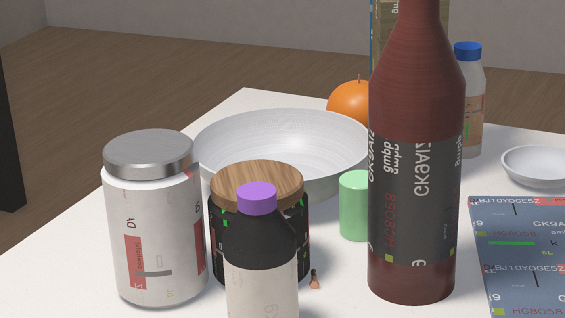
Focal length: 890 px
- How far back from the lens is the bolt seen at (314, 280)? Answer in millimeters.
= 770
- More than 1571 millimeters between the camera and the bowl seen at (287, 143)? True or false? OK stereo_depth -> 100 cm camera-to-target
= False.
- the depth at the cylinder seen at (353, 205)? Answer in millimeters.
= 824
